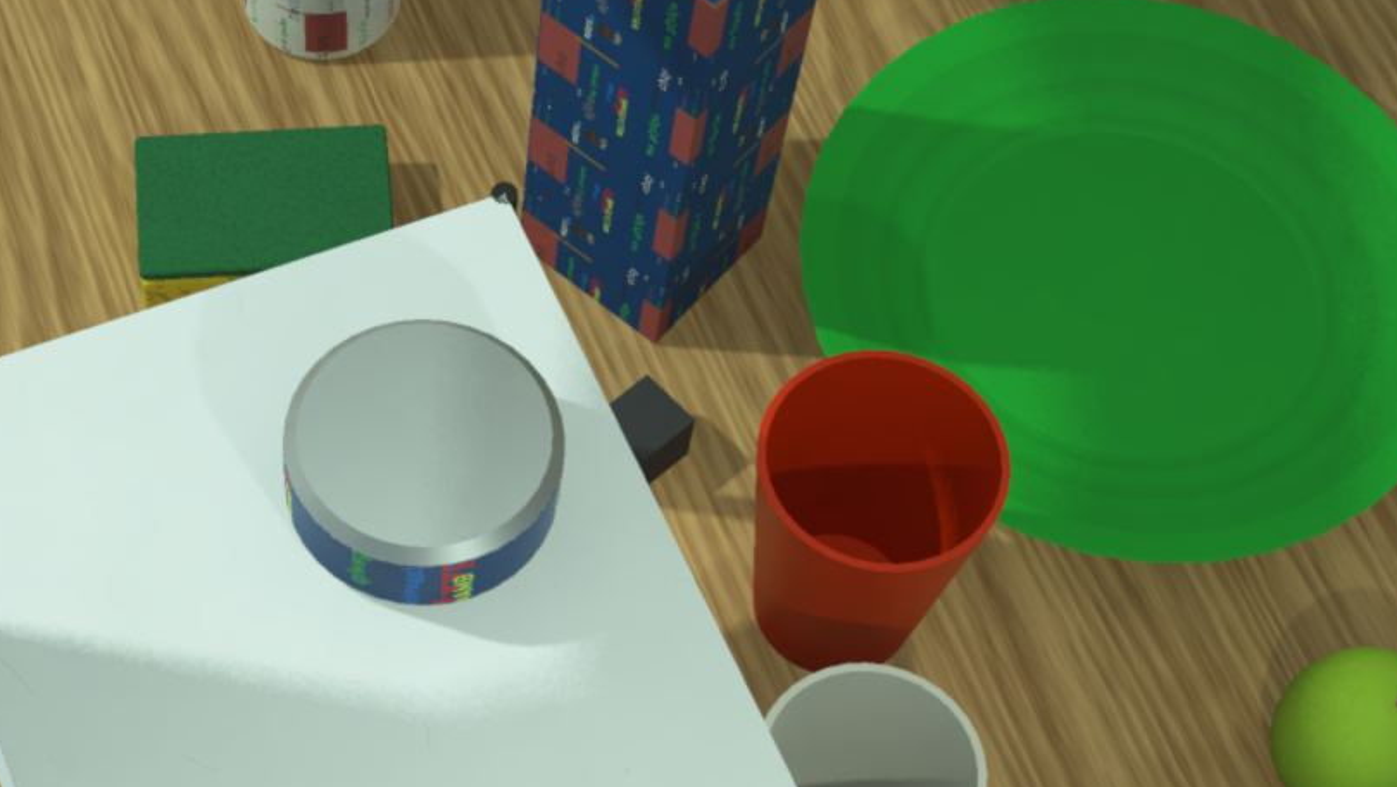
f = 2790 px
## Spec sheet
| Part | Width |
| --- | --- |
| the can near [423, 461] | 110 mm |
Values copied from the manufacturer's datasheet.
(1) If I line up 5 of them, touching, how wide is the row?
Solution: 550 mm
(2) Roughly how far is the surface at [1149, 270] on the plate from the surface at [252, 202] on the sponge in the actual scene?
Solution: about 476 mm
